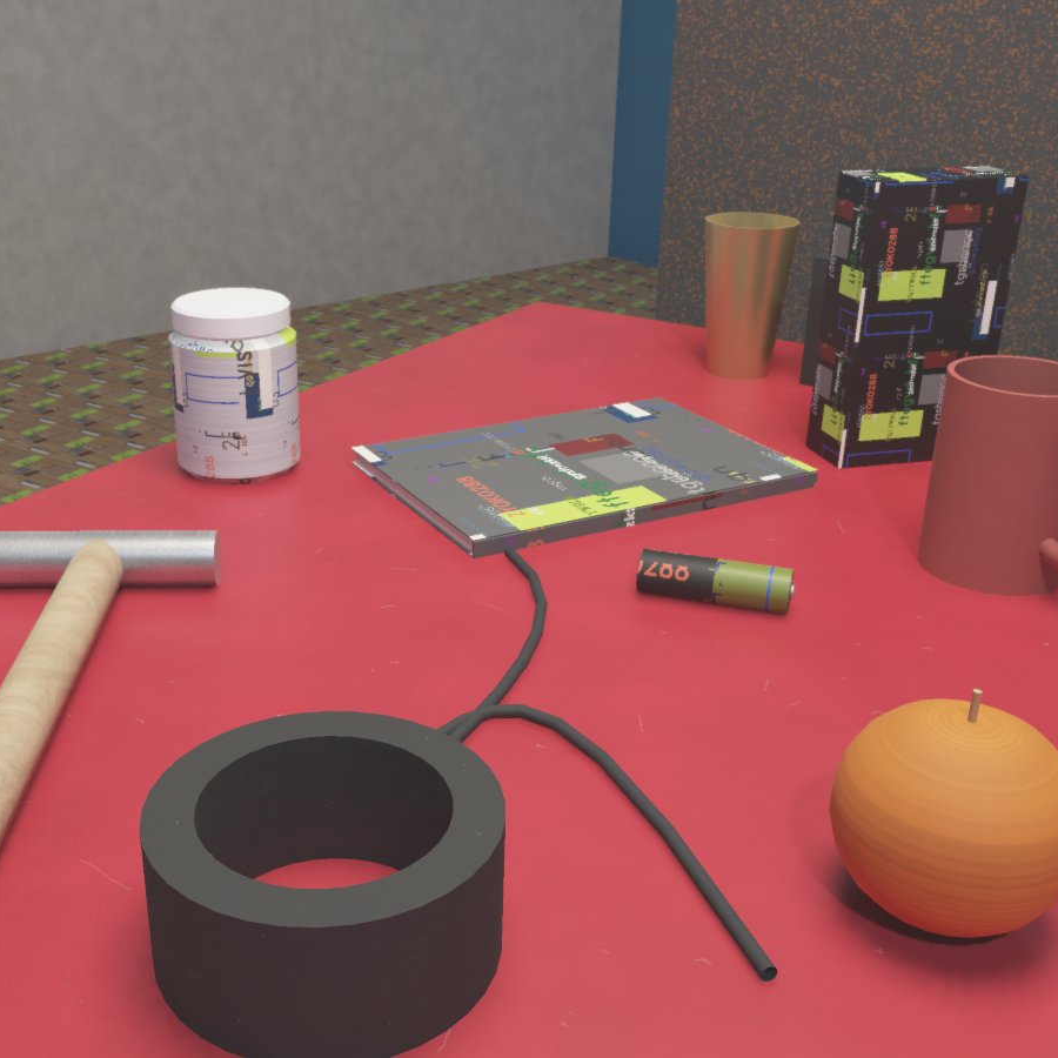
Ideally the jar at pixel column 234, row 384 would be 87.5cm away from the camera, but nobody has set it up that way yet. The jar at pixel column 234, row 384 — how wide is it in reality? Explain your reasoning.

Depth ~ 74.4 cm
Endpoints: (173, 388), (296, 383)
Span in pixels = sqrt((296 - 173)**2 + (388 - 383)**2) = 123 px
Focal length ~ 1320 px
Actual span = depth * span in pixels / focal length = 74.4 * 123 / 1320 = 6.9 cm
